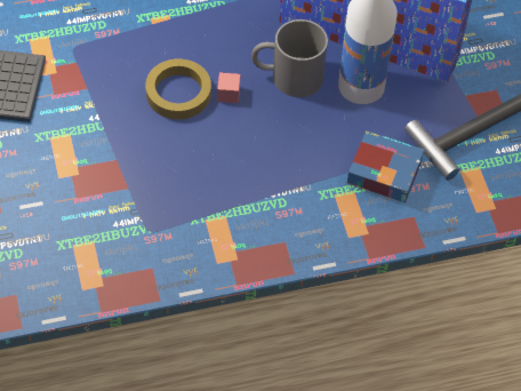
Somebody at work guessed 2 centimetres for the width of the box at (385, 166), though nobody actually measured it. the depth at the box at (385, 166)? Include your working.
True span: about 9.7 cm
Endpoints: (356, 156), (415, 176)
Apparent span = sqrt((415 - 356)^2 + (176 - 156)^2) = 62 px
Focal length: about 1500 px
Distance = focal length * true span / apparent span = 1500 * 9.7 / 62 = 234.7 cm
